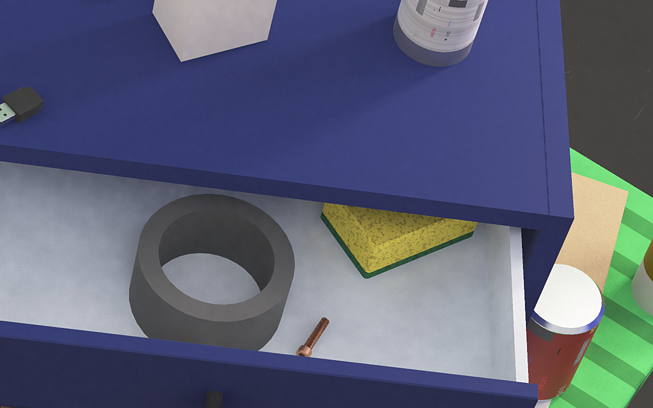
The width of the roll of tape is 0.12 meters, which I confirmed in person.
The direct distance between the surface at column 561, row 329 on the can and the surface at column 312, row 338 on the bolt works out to 0.55 meters.
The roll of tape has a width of 0.12 meters.
